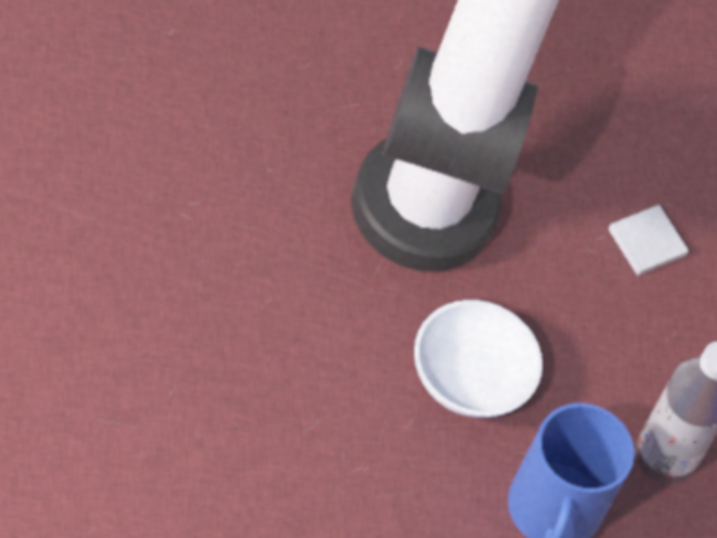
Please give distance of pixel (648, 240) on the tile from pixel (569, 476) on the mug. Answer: 0.26 m.
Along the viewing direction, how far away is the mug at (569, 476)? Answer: 4.16 m.
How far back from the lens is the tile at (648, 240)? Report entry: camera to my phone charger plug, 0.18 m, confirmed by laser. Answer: 4.29 m.
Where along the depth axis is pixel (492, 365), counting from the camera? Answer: 4.2 m.
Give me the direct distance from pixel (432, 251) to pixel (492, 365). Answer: 0.12 m.
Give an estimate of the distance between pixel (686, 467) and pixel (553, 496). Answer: 0.16 m.
